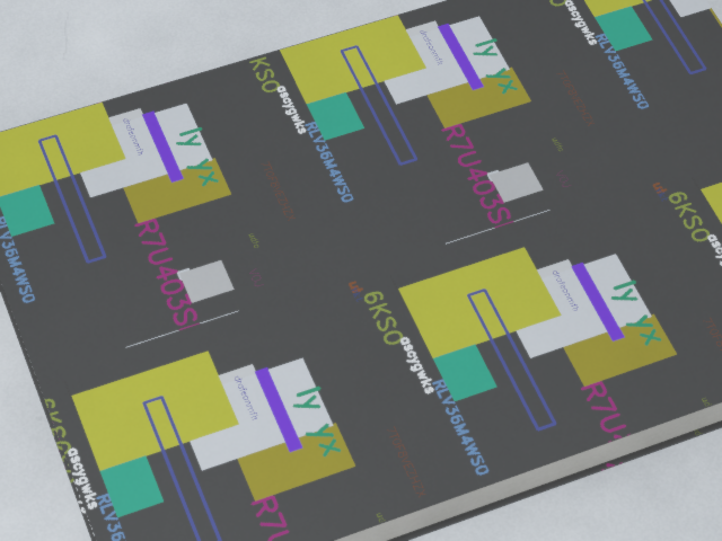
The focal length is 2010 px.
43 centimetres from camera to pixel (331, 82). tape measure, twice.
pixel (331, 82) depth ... 43 centimetres
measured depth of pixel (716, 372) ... 39 centimetres
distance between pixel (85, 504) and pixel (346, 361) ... 6 centimetres
